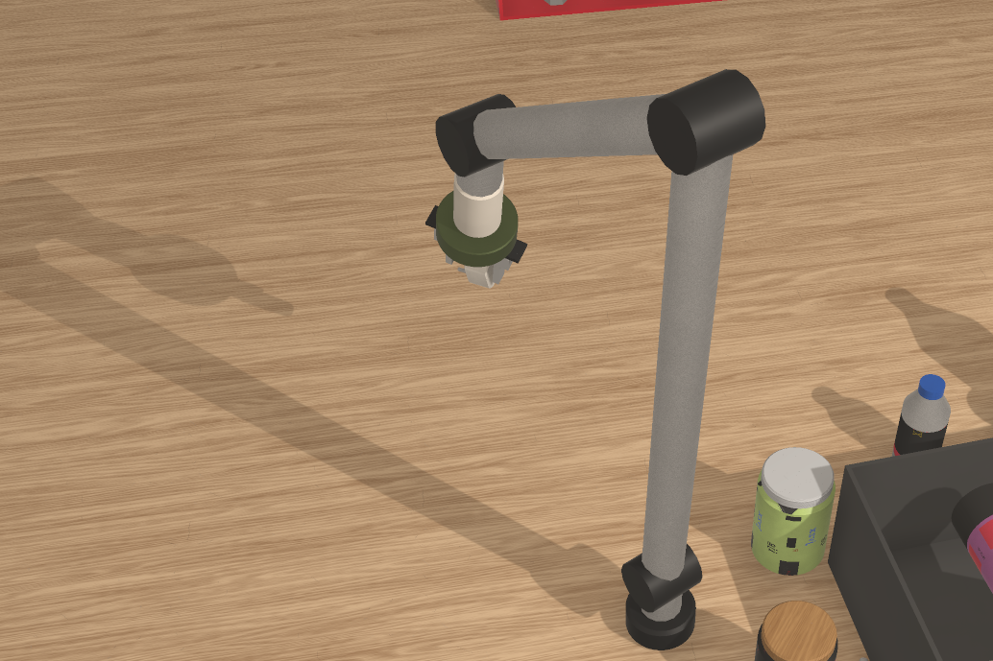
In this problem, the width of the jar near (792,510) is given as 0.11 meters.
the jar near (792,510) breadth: 0.11 meters
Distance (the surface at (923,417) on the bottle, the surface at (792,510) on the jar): 0.31 meters
